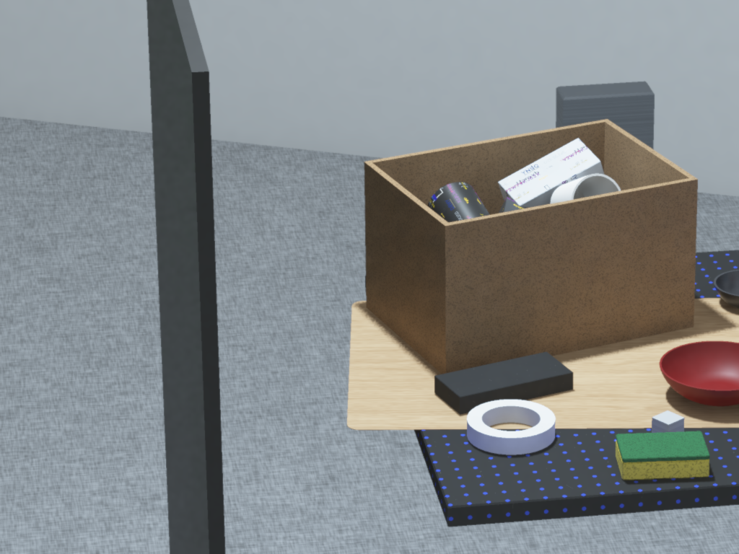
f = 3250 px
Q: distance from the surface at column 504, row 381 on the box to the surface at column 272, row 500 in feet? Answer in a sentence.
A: It's about 5.9 ft.
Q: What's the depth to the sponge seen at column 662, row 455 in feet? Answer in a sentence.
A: Its depth is about 13.4 ft.
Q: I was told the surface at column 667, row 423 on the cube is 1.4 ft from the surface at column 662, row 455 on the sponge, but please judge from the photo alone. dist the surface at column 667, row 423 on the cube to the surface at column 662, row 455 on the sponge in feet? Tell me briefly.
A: 0.3 ft or so.
